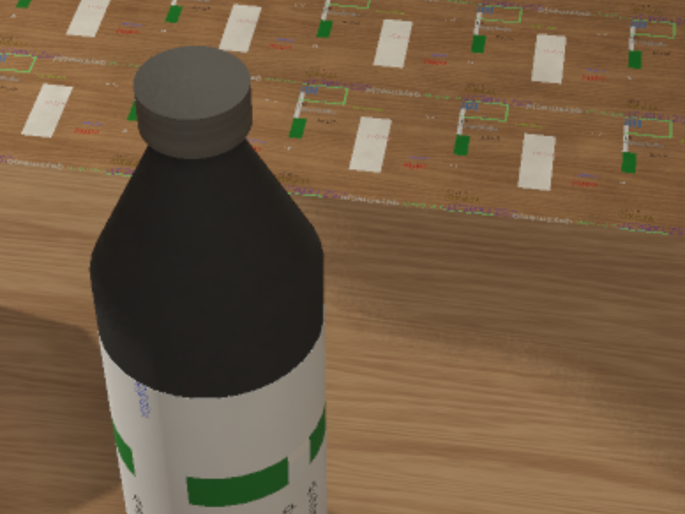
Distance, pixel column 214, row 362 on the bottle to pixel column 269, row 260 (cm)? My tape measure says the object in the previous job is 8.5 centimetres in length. 3.2 centimetres
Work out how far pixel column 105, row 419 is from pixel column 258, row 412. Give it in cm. 16.5 centimetres
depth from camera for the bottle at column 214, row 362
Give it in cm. 45.2 centimetres
